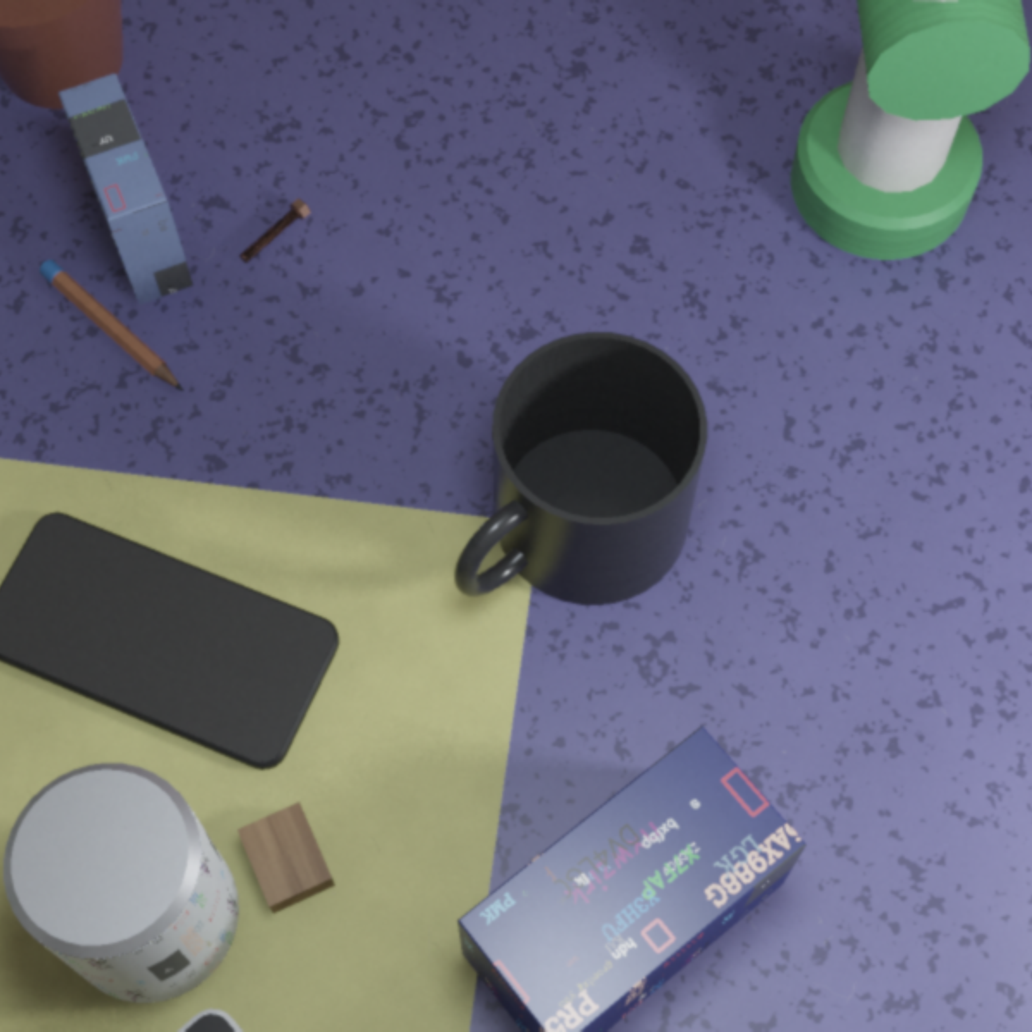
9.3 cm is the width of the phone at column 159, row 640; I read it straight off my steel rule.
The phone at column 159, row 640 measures 9.3 cm across.
